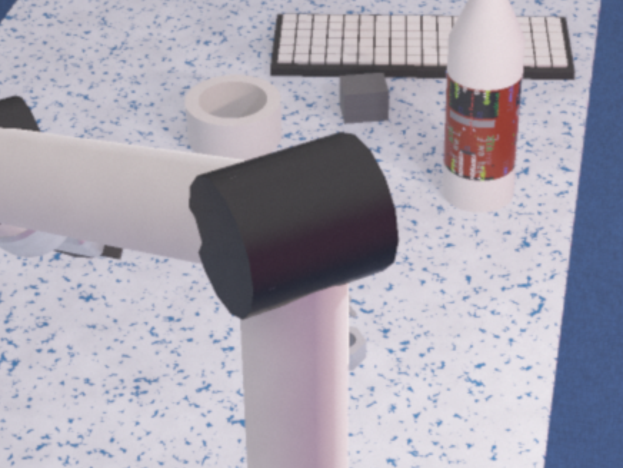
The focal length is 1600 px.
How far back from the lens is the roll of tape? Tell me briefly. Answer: 1.8 m or so.
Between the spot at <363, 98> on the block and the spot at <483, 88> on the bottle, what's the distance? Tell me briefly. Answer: They're about 0.24 m apart.
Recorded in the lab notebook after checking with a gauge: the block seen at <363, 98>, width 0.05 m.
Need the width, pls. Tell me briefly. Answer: That's given as 0.05 m.
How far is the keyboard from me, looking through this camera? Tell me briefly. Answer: 1.75 m.
